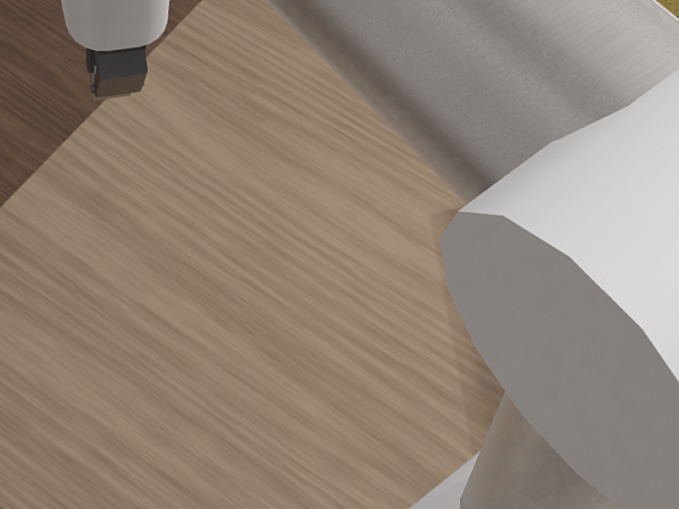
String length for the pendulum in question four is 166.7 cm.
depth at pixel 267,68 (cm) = 101.4
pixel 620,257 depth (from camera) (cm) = 29.4
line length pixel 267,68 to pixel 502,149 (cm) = 68
